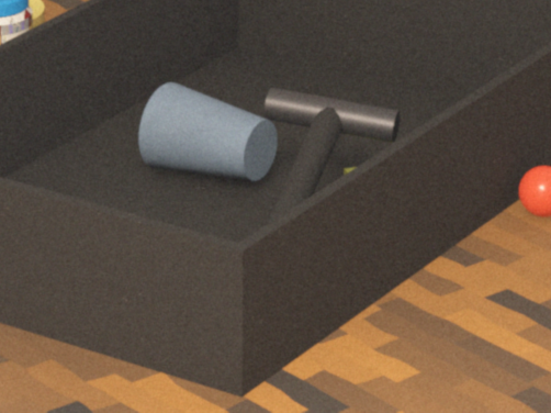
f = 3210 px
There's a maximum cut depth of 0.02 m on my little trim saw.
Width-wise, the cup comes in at 0.07 m.
